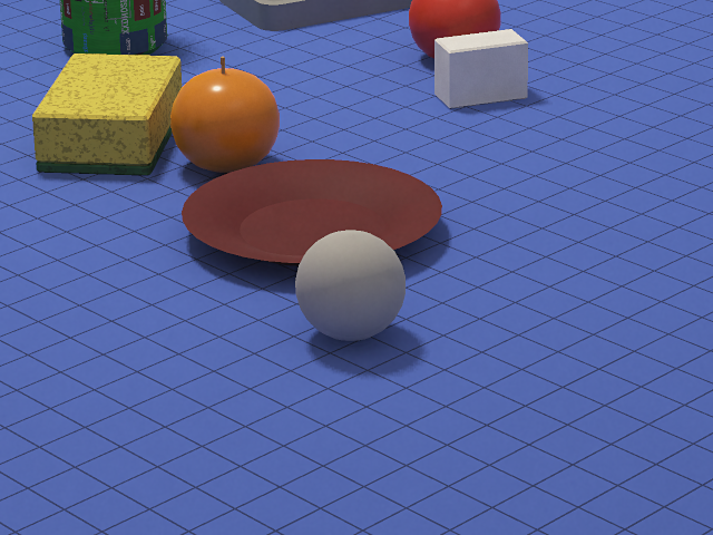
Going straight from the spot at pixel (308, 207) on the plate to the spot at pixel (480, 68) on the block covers 20.2 cm.
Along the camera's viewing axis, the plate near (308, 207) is 138 cm out.
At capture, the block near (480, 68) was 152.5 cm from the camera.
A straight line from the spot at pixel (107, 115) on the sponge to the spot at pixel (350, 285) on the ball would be 28.8 cm long.
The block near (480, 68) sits 152.5 cm from the camera.
